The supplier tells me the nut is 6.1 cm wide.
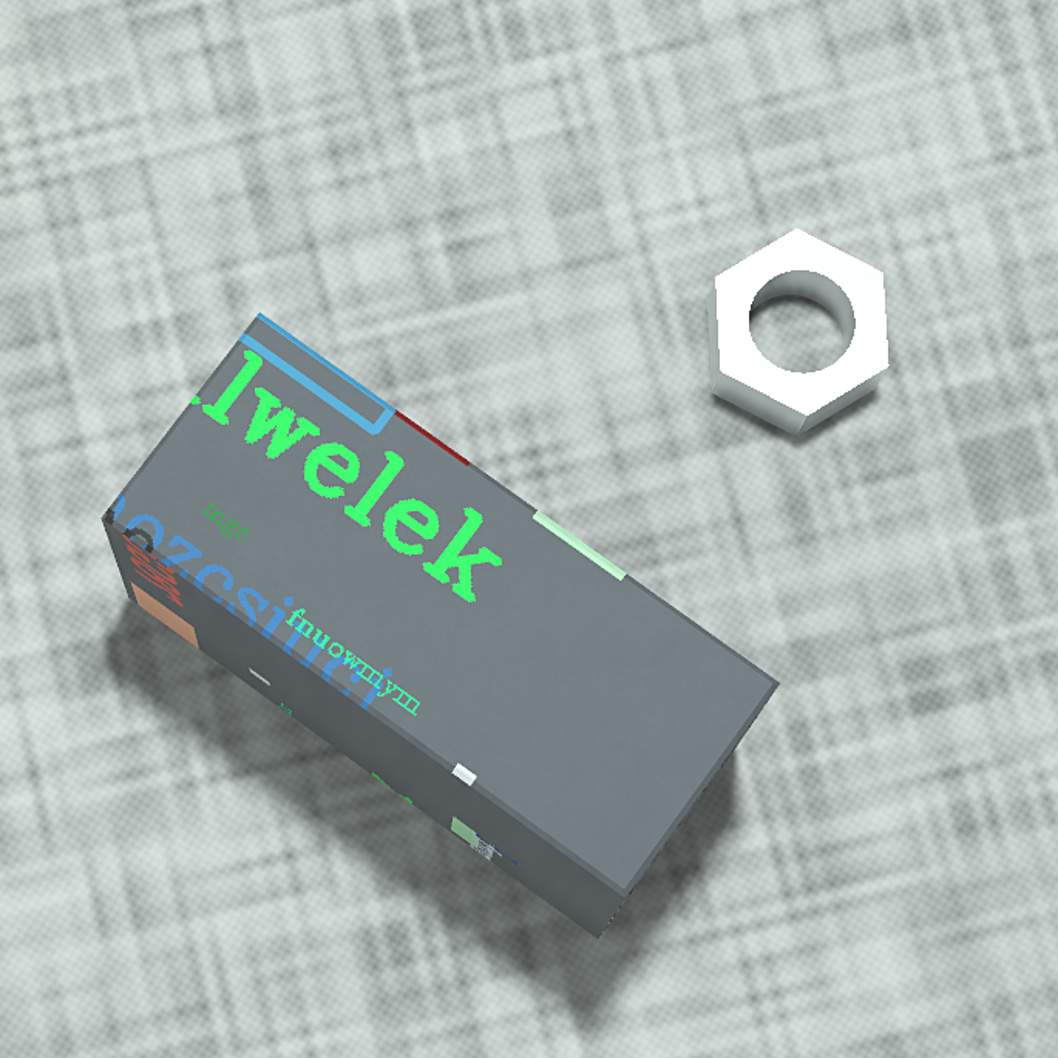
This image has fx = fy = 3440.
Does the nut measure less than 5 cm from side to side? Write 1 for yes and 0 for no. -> 0
